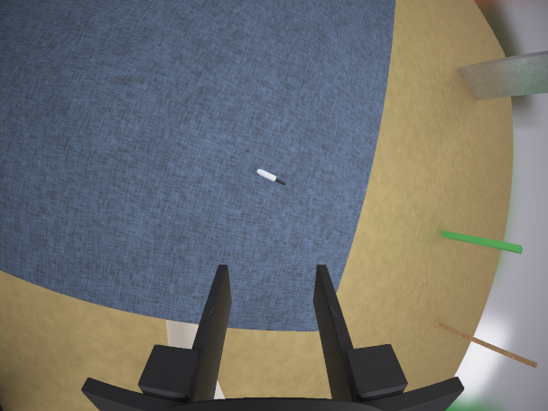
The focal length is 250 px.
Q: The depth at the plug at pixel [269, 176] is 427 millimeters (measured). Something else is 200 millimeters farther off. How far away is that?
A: It works out to 627 millimeters.
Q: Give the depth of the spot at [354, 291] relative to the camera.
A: It's 1815 millimeters away.
